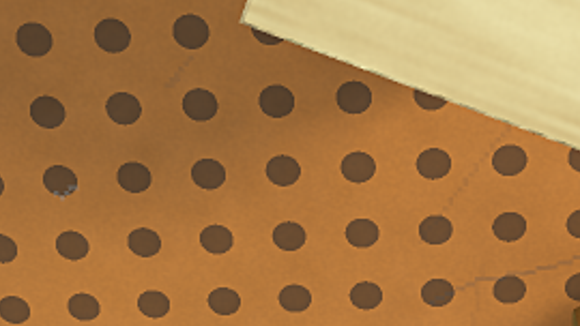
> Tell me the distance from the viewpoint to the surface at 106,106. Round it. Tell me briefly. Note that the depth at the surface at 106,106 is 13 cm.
It's 13 cm away.
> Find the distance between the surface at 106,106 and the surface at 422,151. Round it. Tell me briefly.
It comes to 4 cm.
